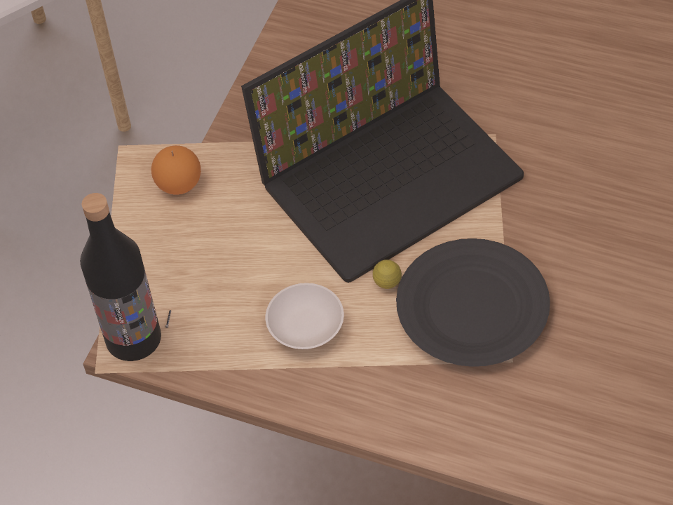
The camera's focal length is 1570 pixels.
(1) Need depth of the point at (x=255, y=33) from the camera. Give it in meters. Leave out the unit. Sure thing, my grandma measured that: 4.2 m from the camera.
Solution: 4.2
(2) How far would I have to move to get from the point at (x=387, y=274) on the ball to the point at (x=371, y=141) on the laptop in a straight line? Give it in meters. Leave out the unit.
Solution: 0.3
